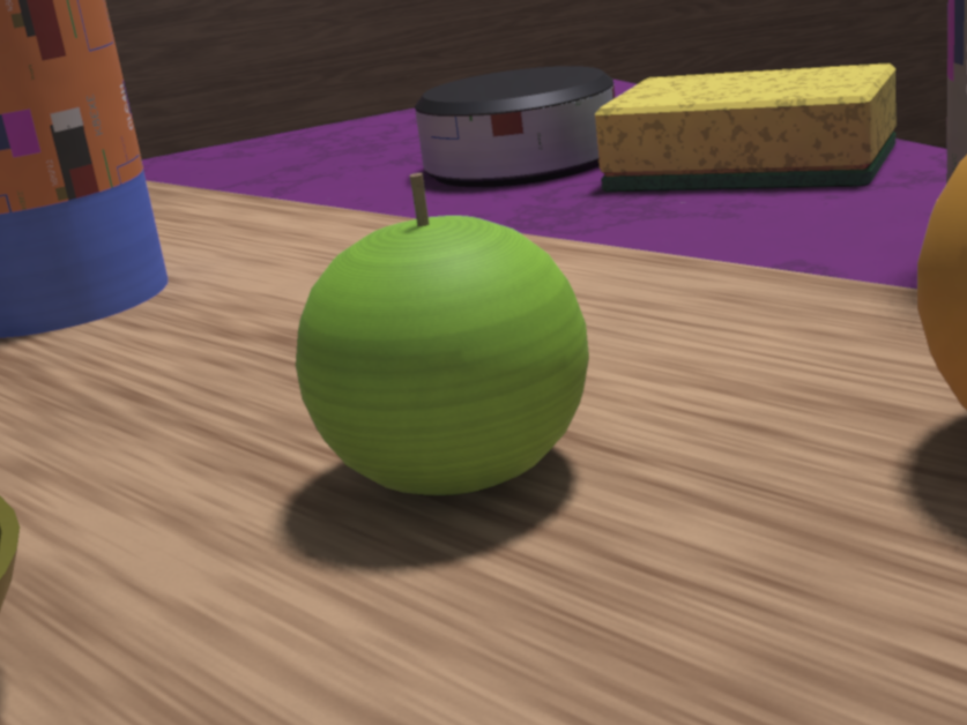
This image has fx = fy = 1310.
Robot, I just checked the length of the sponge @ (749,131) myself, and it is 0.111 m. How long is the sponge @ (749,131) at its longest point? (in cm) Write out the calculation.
Real size = 11.1 cm, as given
Answer: 11.1 cm
